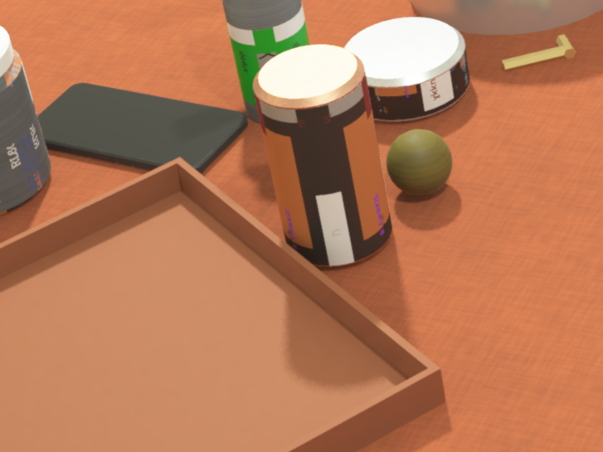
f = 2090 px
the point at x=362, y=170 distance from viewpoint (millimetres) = 1225
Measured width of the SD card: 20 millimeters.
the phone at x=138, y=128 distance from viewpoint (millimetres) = 1413
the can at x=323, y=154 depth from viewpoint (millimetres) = 1207
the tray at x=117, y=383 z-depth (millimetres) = 1199
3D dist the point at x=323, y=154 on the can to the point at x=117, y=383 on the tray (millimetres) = 178
